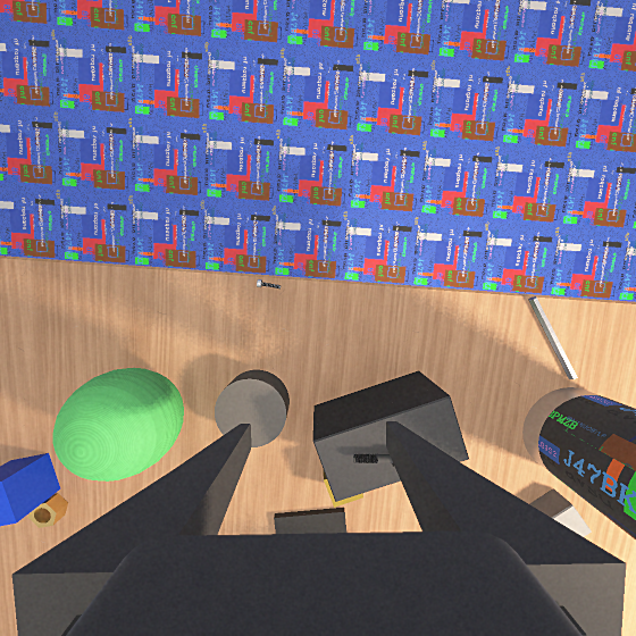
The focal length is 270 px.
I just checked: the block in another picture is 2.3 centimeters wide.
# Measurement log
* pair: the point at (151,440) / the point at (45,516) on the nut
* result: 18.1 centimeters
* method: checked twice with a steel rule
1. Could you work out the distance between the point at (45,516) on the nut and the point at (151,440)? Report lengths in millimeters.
181 millimetres
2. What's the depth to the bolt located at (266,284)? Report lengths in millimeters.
around 220 millimetres
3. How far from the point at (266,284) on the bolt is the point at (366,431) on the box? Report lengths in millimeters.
around 135 millimetres
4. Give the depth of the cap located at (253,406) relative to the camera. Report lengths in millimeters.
around 210 millimetres
